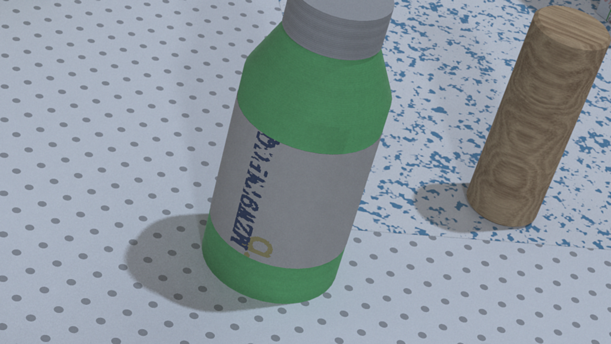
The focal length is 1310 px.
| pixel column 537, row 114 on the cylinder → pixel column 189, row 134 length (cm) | 12 |
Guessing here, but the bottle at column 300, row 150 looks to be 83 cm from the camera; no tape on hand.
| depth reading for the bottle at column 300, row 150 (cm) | 38 |
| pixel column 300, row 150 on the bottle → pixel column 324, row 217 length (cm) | 3 |
